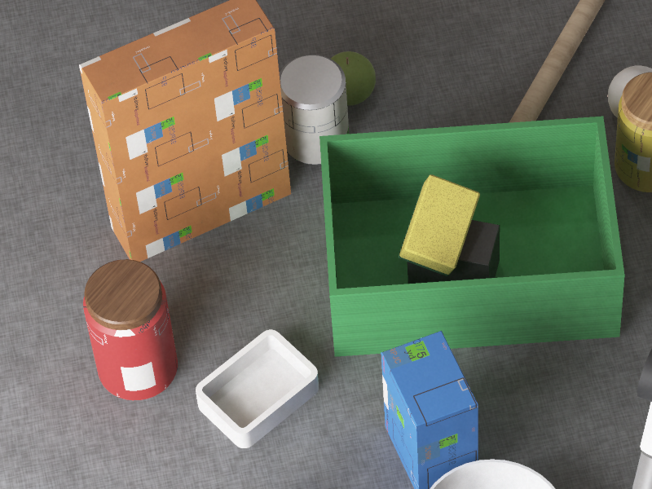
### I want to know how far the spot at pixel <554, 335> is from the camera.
About 2.9 m from the camera.

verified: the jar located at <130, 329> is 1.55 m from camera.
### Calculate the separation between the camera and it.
1.55 m, as you mentioned.

